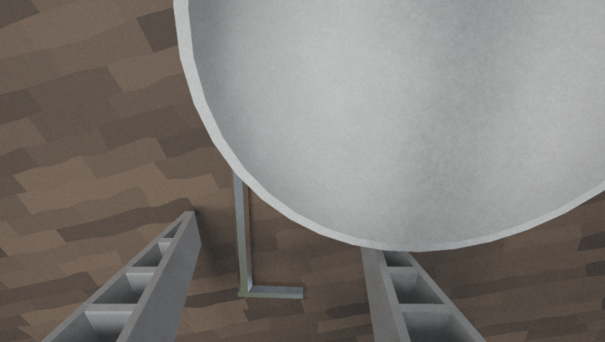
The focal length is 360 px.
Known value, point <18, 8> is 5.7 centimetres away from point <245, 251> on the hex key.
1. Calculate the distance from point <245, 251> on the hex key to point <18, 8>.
From what you told me, 5.7 centimetres.
